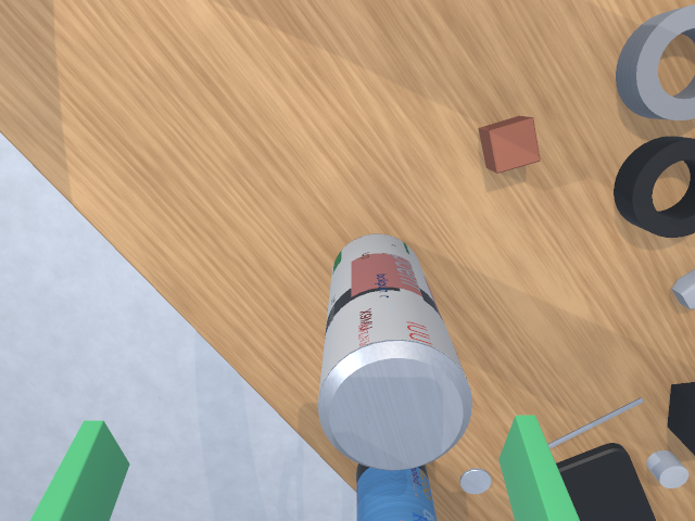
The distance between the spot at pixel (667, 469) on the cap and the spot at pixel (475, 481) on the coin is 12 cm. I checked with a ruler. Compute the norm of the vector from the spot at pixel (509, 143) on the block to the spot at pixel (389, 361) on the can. 13.7 cm
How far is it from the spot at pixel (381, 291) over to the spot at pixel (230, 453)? 135.3 cm
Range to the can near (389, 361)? 14.5 cm
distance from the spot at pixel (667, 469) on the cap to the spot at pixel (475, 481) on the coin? 12 cm
